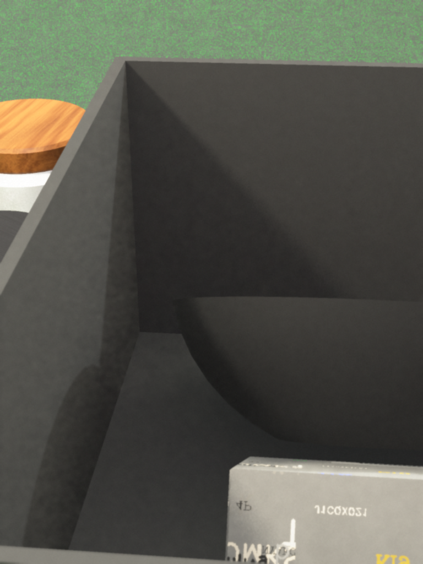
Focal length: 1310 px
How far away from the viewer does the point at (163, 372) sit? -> 28.9 inches
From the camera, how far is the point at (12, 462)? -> 19.6 inches
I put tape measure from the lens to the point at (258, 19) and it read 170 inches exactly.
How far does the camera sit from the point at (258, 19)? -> 170 inches
